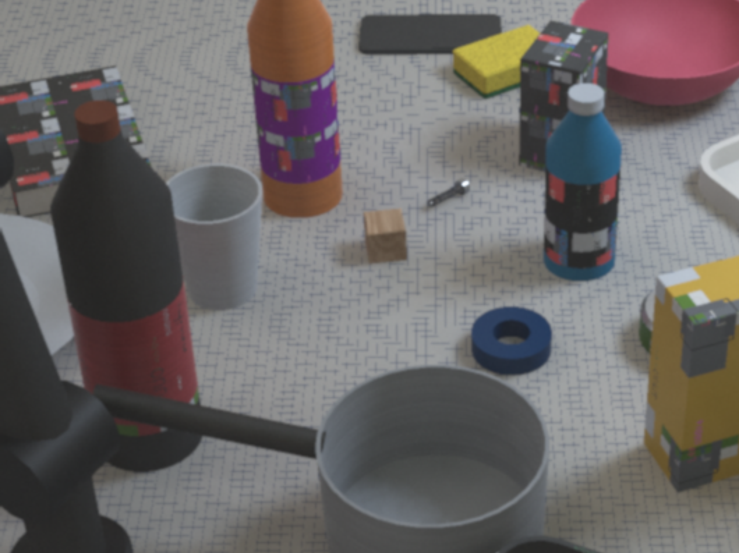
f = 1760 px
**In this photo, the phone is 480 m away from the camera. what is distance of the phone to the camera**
480 m can't be right. It looks like about 1.9 m.

